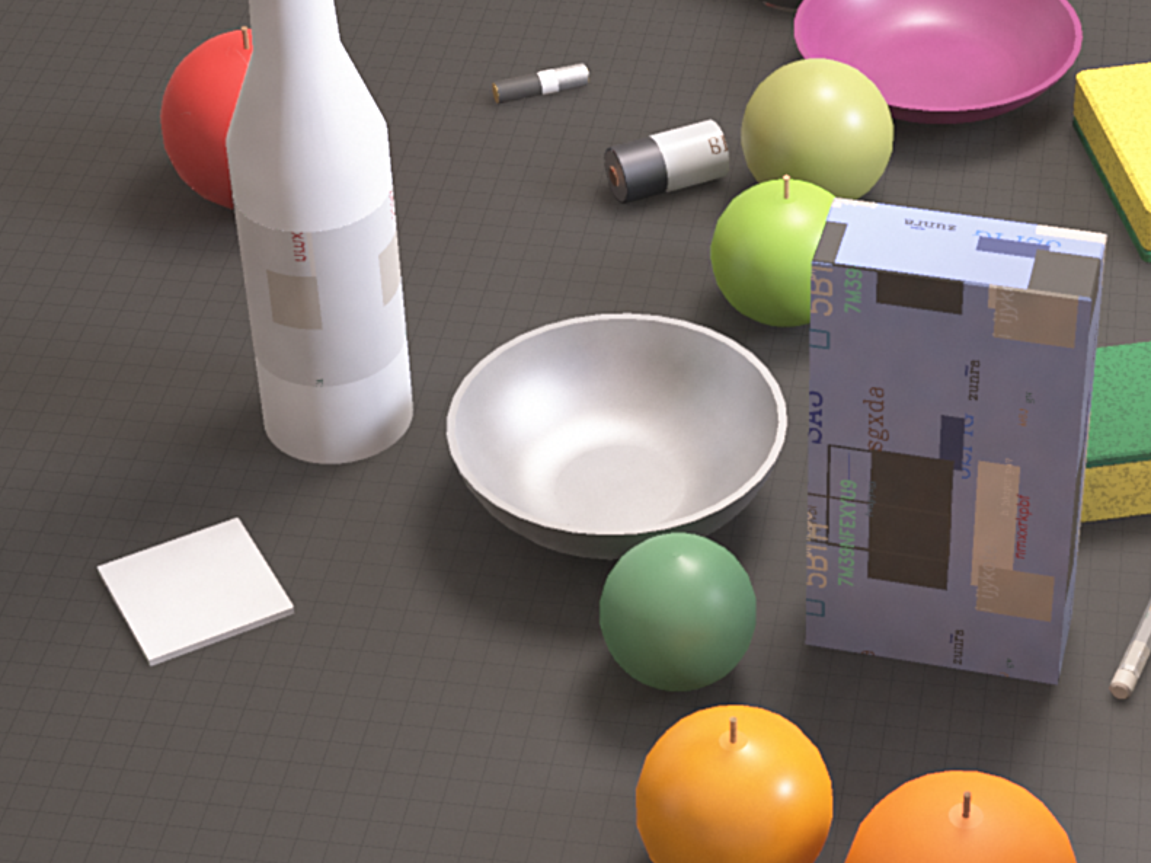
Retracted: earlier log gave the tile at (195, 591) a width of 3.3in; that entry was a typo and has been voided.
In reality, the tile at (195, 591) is 2.2in wide.
